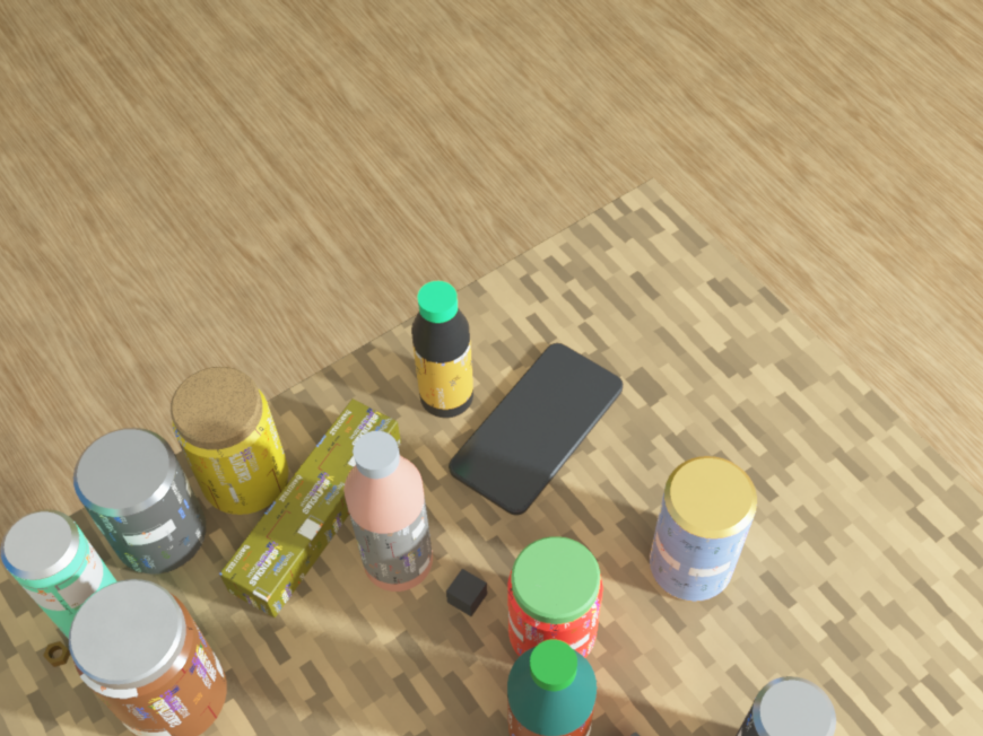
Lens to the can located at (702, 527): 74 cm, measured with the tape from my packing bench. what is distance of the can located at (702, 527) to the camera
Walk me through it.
Distance from the camera = 74.0 cm (your figure)
There's nothing to calculate: the depth is 74.0 cm.
